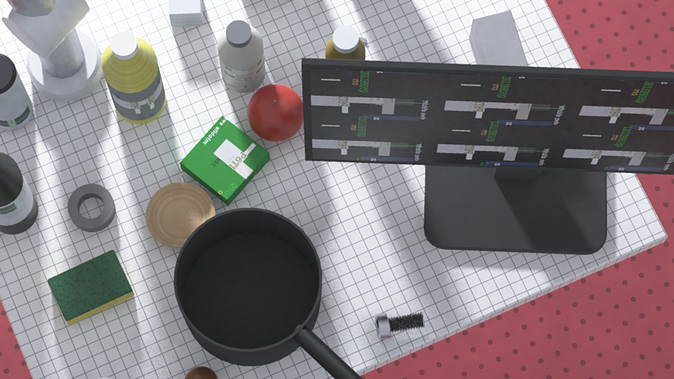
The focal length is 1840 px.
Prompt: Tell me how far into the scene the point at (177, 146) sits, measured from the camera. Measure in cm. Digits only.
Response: 224

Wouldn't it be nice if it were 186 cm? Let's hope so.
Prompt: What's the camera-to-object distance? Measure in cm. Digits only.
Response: 224

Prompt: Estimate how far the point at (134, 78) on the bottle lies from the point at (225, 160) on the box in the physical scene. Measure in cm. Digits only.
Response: 16

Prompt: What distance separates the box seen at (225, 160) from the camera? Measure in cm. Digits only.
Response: 221

